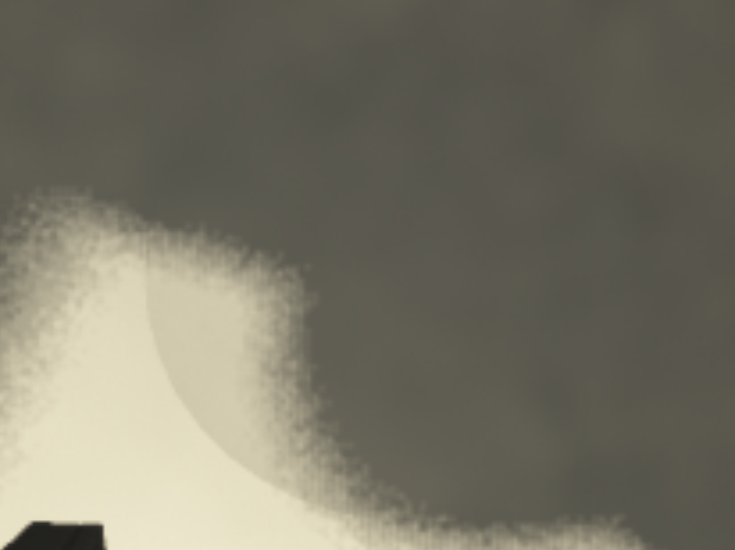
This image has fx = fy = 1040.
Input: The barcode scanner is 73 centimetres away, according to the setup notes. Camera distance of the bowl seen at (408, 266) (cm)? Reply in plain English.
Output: Around 15 centimetres.
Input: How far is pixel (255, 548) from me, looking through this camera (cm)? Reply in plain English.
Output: Looks like 16.6 centimetres.
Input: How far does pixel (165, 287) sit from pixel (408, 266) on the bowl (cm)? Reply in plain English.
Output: They're about 3.6 centimetres apart.
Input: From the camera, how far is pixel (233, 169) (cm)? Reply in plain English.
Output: Pixel (233, 169) sits about 14.6 centimetres away.
